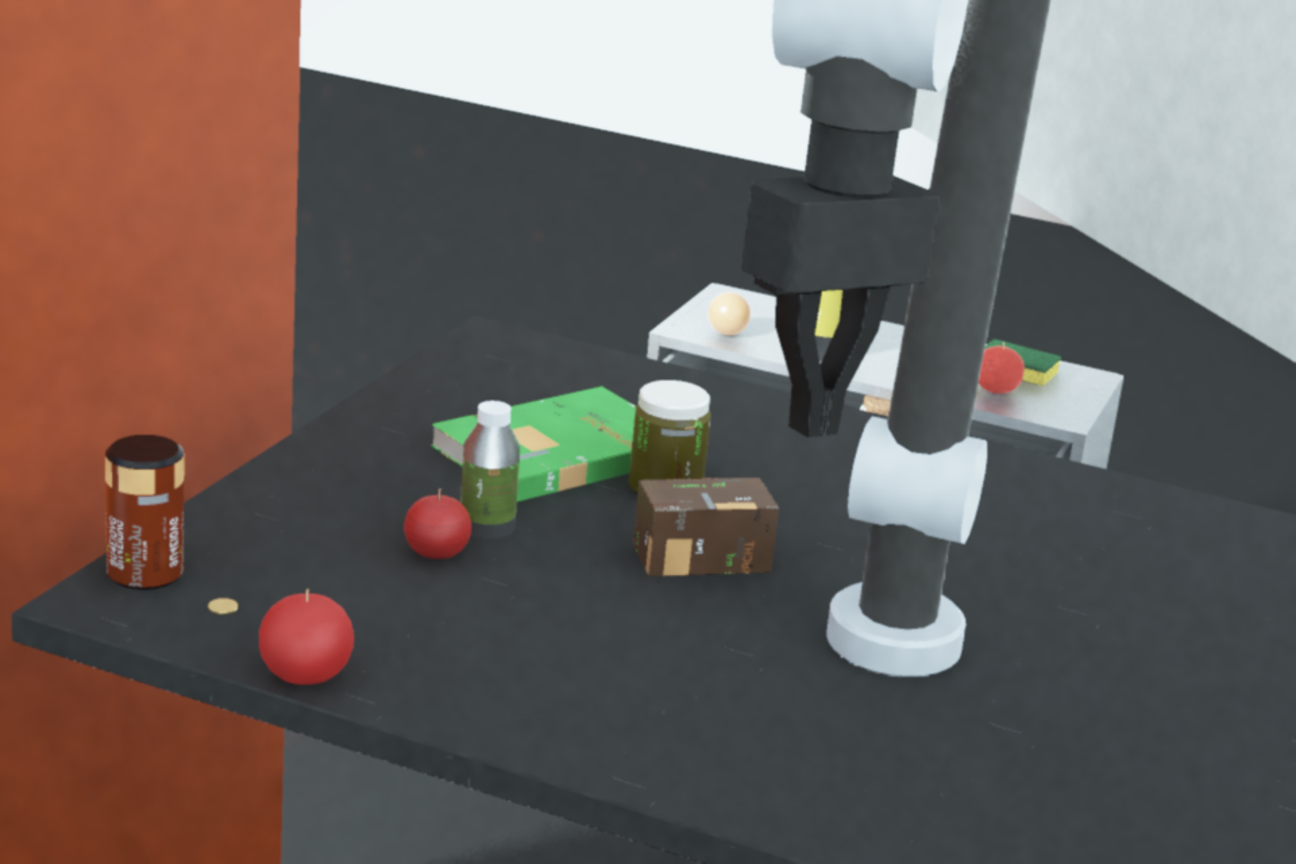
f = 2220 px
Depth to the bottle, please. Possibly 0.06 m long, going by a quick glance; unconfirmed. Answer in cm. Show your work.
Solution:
Actual span ≈ 12.9 cm
Opposite edges: (486, 538), (494, 402)
Apparent span = √((494 − 486)² + (538 − 402)²) = 136 px
Distance from the camera = focal length × actual span / apparent span = 2220 × 12.9 / 136 = 210.6 cm
